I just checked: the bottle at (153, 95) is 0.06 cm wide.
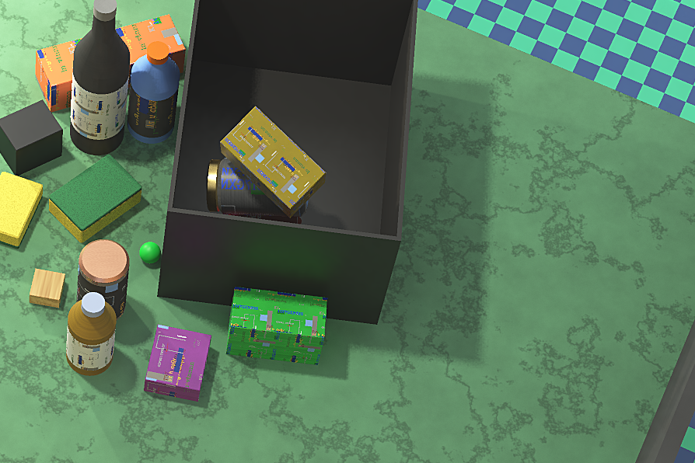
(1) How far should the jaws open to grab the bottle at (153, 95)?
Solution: 0.06 cm can't be right. It looks like about 0.06 m.
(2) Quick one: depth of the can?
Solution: ~3.06 m
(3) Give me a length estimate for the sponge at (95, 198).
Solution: ~0.12 m
